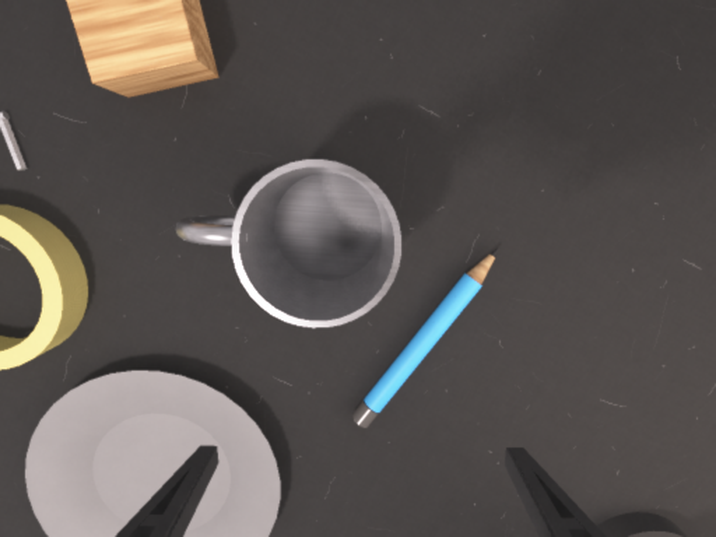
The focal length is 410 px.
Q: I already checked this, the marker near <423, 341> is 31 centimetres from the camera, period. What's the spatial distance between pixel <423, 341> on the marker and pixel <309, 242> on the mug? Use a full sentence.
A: A straight line from pixel <423, 341> on the marker to pixel <309, 242> on the mug would be 11 centimetres long.
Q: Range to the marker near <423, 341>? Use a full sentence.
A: In camera coordinates, the marker near <423, 341> has a depth of 31 centimetres.
